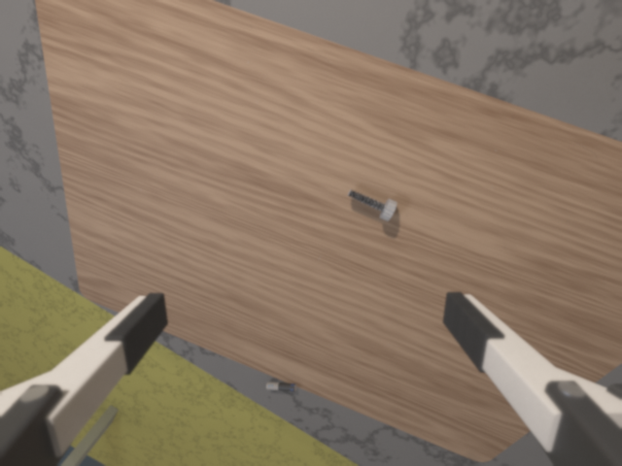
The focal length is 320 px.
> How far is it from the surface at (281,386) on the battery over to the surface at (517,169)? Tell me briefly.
That's roughly 0.395 m.
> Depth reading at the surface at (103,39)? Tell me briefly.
Close to 0.286 m.
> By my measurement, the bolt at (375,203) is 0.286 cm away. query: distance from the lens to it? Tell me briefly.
That 0.286 cm doesn't fit this picture. I'd estimate 0.286 m.
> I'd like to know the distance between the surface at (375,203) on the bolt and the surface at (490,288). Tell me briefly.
Roughly 0.145 m.
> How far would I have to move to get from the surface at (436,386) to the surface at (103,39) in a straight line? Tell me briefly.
It comes to 0.507 m.
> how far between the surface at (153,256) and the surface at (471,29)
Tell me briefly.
They're about 0.398 m apart.
